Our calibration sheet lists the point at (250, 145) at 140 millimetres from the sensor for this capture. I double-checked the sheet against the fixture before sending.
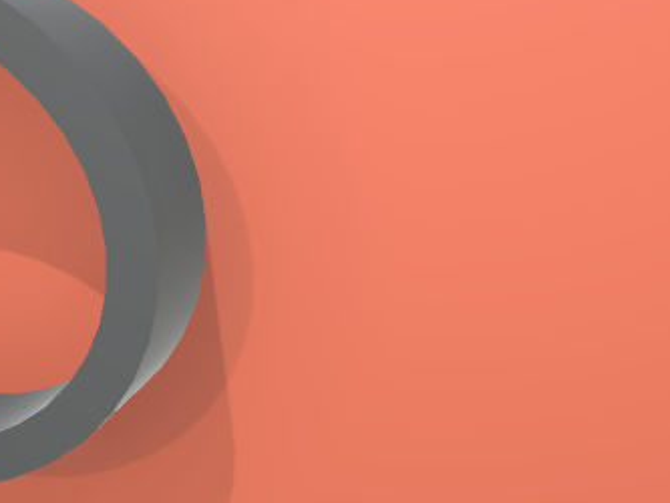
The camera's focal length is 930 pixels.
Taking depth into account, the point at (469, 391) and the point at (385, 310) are 18 millimetres apart.
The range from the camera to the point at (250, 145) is 140 millimetres.
